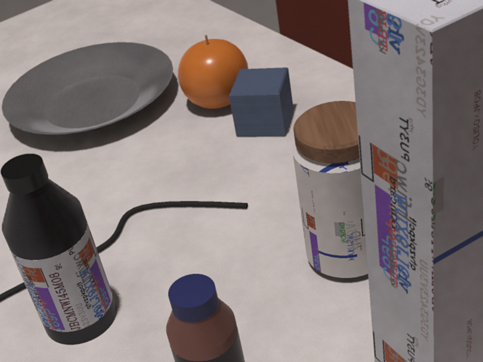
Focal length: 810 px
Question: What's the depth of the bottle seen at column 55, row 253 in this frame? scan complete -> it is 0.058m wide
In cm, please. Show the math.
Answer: Real size ~ 5.8 cm, as given
Edges: (16, 264), (90, 232)
Size in pixels = sqrt((90 - 16)**2 + (264 - 232)**2) = 81 px
Depth = focal length * real size / size in pixels = 810 * 5.8 / 81 = 58.0 cm
